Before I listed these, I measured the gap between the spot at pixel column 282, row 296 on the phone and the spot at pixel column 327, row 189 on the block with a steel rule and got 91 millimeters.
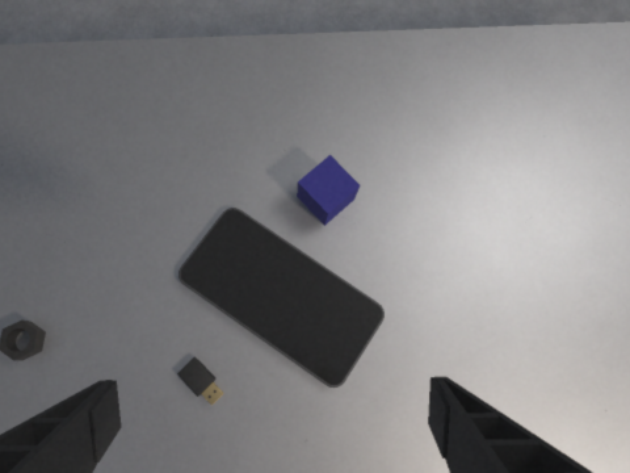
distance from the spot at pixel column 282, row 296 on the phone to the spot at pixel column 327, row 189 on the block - 91 millimeters
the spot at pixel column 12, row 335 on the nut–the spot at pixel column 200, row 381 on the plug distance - 146 millimeters
